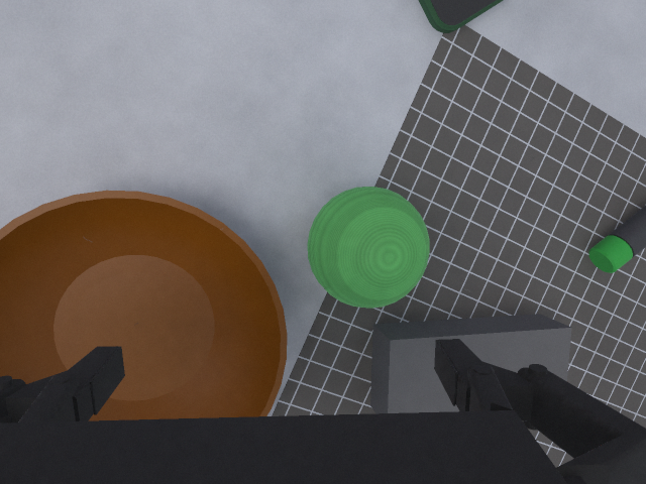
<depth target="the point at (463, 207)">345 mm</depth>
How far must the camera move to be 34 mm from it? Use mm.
311 mm.
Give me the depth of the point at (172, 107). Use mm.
292 mm.
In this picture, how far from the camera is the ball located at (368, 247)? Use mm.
256 mm.
